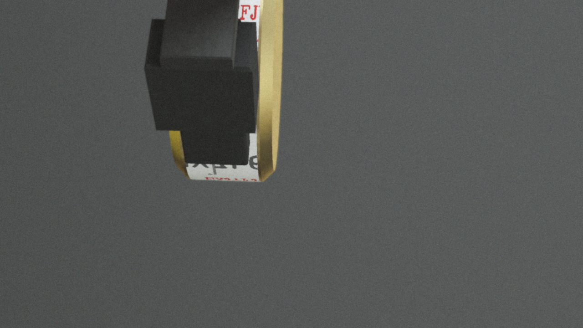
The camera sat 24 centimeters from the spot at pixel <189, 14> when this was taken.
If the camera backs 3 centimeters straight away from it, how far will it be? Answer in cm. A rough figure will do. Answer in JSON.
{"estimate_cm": 27}
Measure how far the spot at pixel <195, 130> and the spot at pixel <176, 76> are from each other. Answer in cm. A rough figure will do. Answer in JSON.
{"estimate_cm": 2}
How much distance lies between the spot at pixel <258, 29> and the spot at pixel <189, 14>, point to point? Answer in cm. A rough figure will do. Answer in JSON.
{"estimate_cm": 5}
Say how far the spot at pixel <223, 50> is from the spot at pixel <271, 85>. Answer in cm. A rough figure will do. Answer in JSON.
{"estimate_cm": 6}
